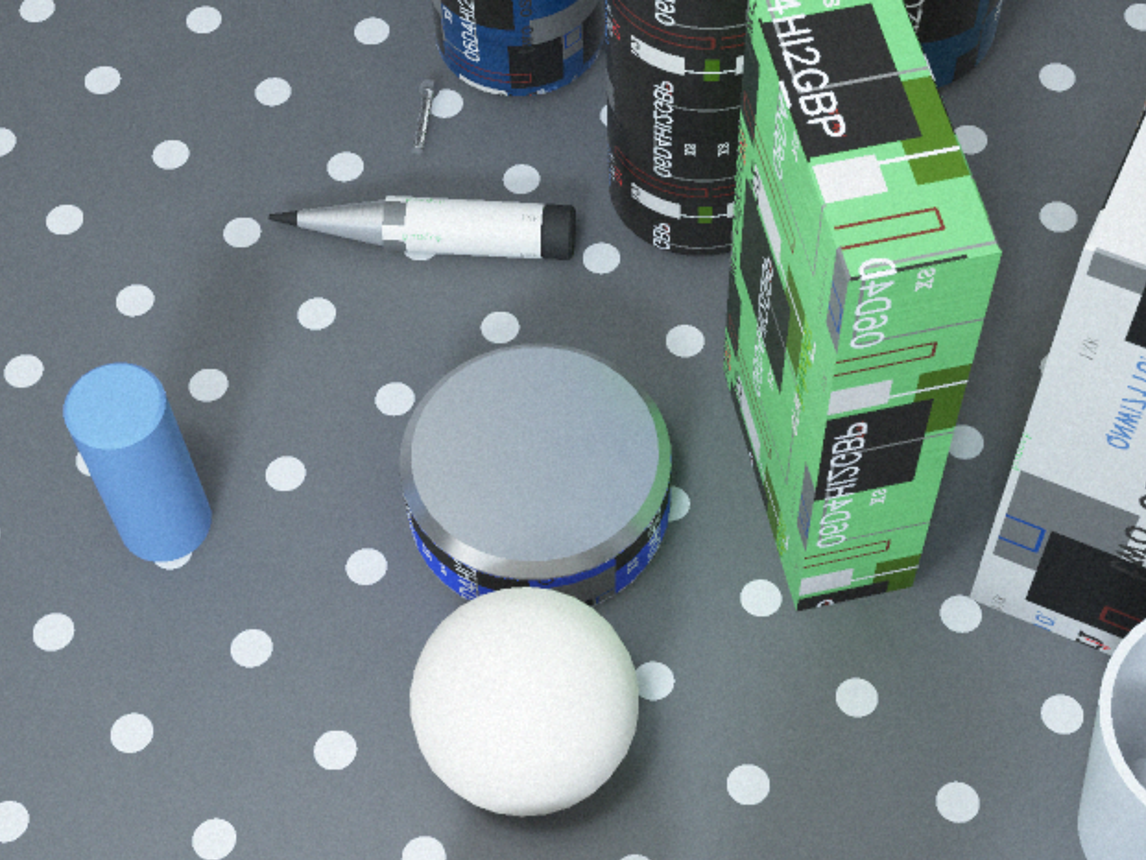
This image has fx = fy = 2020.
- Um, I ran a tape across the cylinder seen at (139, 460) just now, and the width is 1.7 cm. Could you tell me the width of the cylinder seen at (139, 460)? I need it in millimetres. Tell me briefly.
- 17 millimeters wide.
